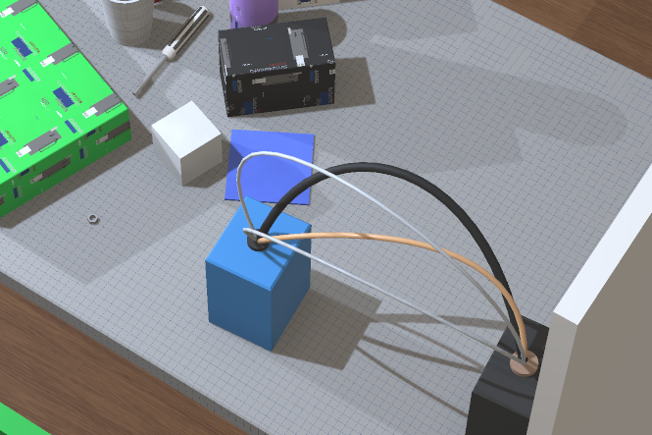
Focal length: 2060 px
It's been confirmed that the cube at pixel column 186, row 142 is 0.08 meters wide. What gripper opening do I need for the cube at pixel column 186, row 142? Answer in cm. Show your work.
True size ~ 8.0 cm (given)
There's nothing to calculate: the width is 8.0 cm.
